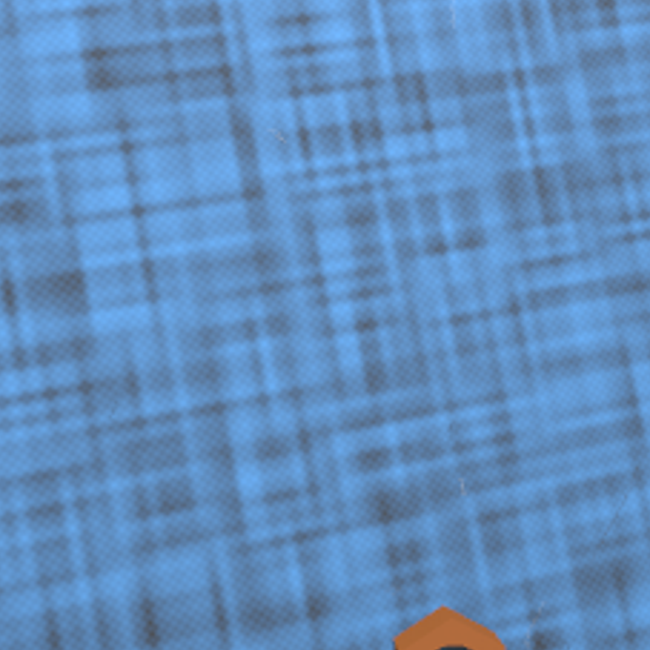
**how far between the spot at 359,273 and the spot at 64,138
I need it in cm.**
5

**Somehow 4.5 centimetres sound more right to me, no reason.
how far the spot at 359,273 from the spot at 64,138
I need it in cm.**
5

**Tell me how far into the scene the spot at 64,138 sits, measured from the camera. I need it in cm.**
14.2

